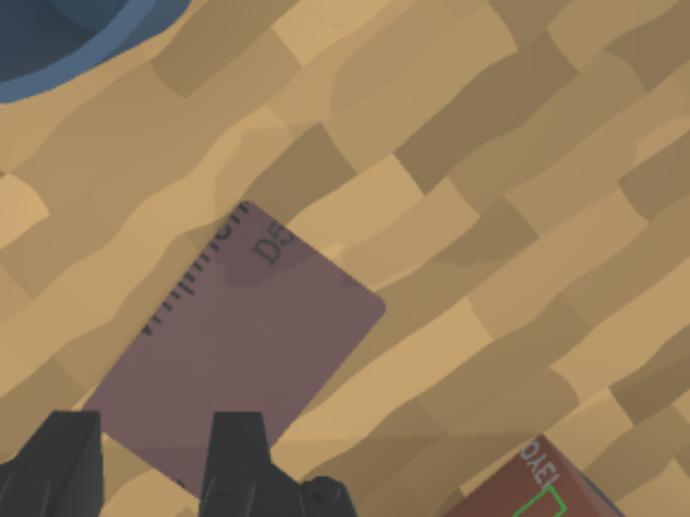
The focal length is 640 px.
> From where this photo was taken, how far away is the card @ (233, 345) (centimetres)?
about 19.6 cm
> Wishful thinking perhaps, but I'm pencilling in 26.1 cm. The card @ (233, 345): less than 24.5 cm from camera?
yes
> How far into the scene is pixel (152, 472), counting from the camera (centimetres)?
about 20.8 cm
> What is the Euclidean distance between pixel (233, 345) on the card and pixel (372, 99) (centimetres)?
about 8.4 cm
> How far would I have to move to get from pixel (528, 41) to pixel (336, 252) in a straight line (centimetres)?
about 8 cm
